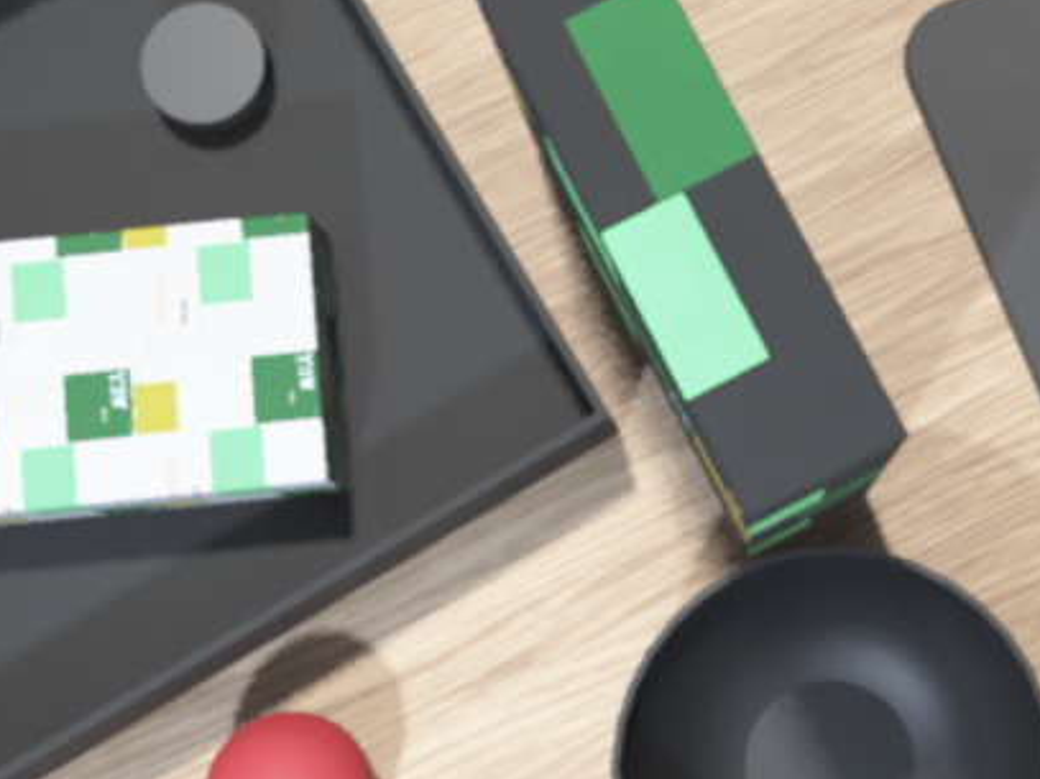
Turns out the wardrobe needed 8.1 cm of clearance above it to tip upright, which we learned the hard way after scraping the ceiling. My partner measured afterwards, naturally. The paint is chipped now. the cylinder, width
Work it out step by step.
Distance ~ 107.5 cm
Opposite edges: (160, 21), (256, 116)
Size in the image = sqrt((256 - 160)**2 + (116 - 21)**2) = 135 px
Focal length ~ 2610 px
True size = distance * size in the image / focal length = 107.5 * 135 / 2610 = 5.6 cm
